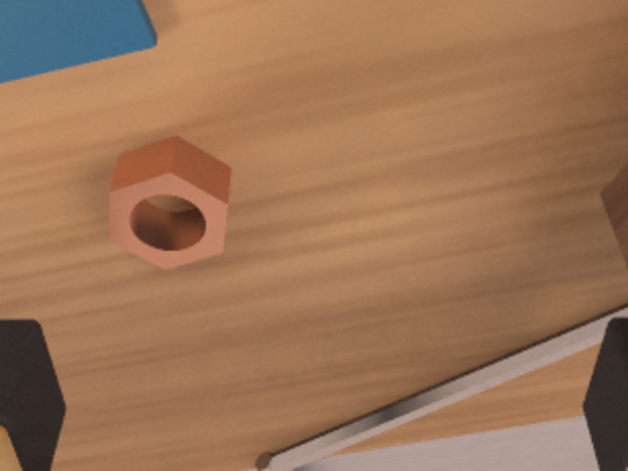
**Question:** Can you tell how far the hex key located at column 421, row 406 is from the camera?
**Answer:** 16 centimetres

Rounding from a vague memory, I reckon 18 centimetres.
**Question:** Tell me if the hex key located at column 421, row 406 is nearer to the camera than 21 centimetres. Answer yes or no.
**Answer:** yes

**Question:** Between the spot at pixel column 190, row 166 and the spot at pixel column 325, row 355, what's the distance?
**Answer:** 5 centimetres

